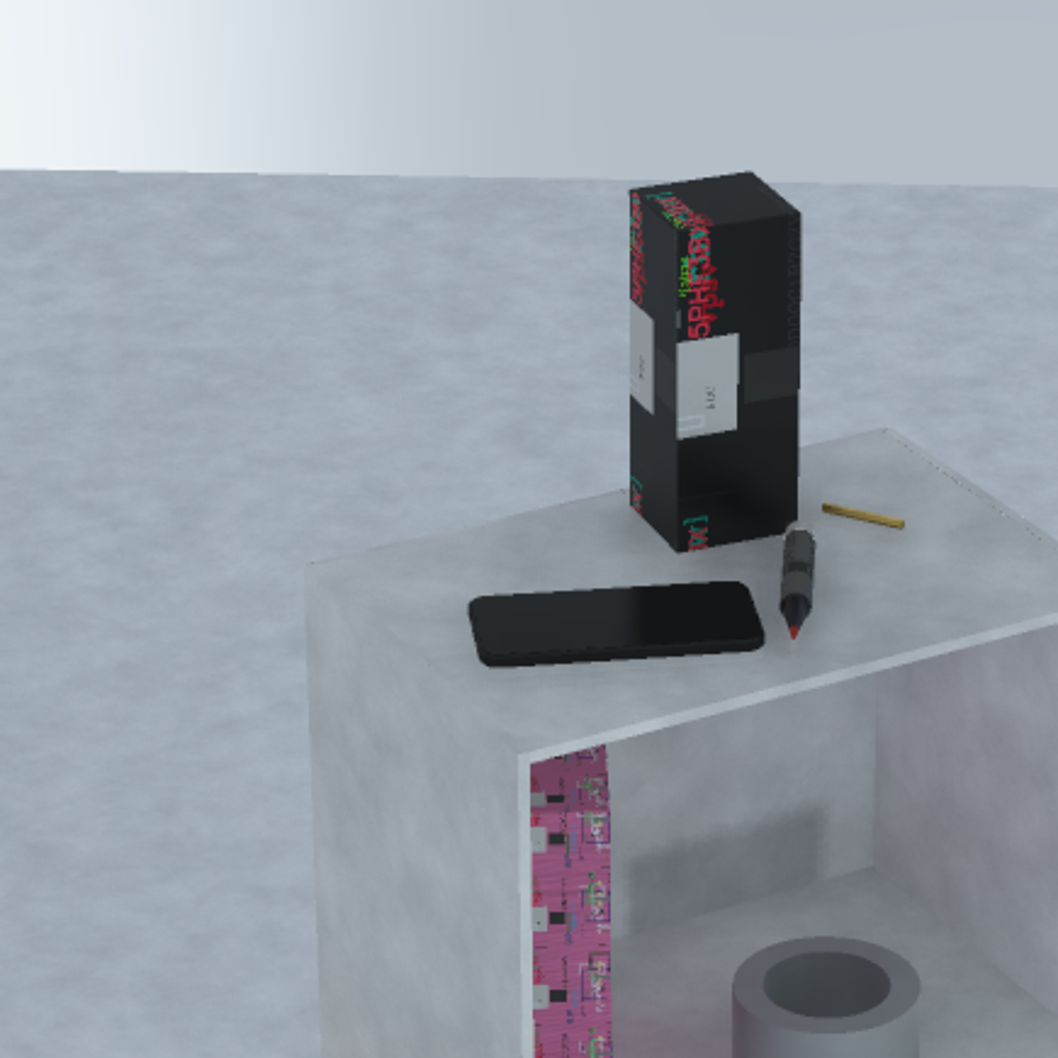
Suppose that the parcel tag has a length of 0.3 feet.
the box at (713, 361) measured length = 0.7 feet
